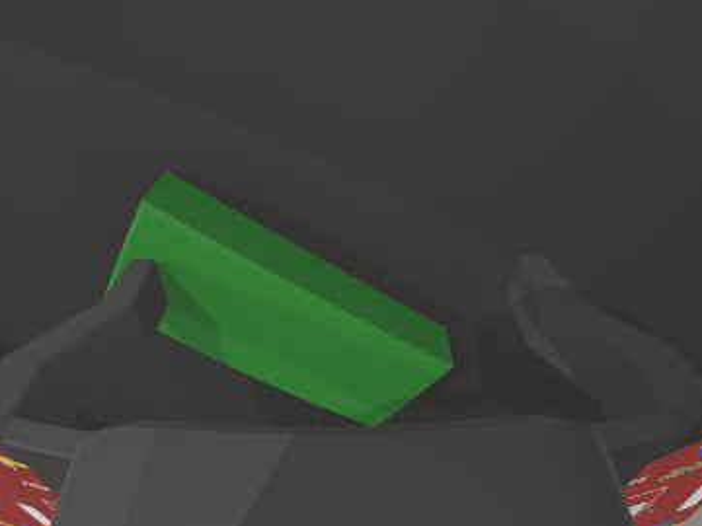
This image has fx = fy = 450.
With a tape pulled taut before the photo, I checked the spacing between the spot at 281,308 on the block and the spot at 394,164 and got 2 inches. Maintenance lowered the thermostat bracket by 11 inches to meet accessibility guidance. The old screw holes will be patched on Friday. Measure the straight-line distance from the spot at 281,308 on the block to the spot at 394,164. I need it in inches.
That's given as 2 inches.
